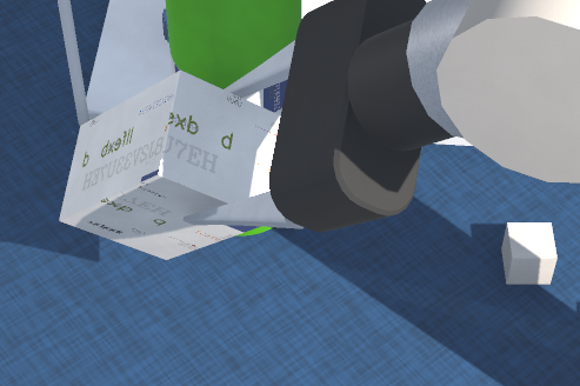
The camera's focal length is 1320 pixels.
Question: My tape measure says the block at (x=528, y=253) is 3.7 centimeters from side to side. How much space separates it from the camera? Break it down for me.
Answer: Physical span ≈ 3.7 cm (your figure)
Edges: (502, 253), (555, 253)
Apparent span = 555 − 502 = 53 px
Distance = focal length × physical span ÷ apparent span = 1320 × 3.7 ÷ 53 = 92.2 cm
